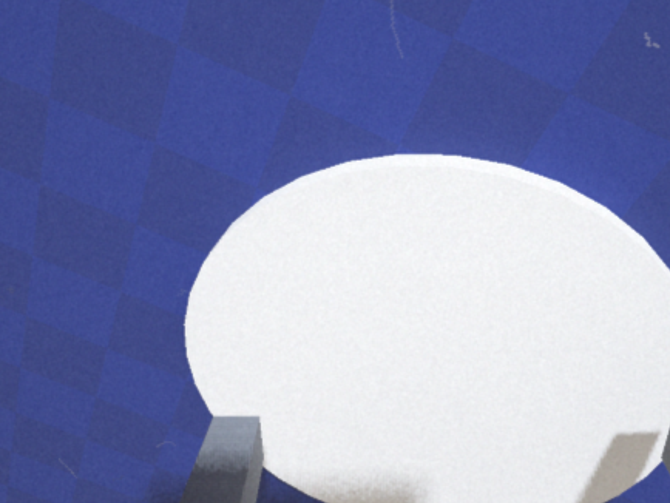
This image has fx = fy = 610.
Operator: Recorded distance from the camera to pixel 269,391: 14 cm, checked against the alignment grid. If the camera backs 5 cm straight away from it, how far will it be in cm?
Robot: 19 cm
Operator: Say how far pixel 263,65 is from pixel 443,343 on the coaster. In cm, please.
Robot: about 6.3 cm
